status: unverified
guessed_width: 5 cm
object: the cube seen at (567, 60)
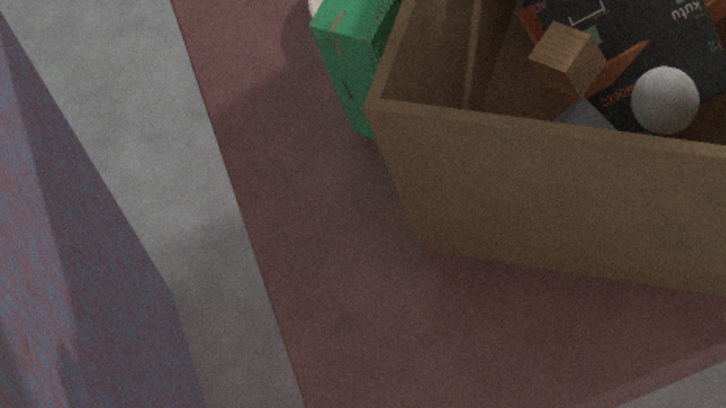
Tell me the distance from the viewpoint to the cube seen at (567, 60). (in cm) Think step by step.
Actual size ≈ 5.3 cm
Edges: (540, 41), (594, 77)
Apparent size = √((594 - 540)² + (77 - 41)²) = 65 px
Focal length ≈ 2260 px
Depth = focal length × actual size / apparent size = 2260 × 5.3 / 65 = 184.3 cm
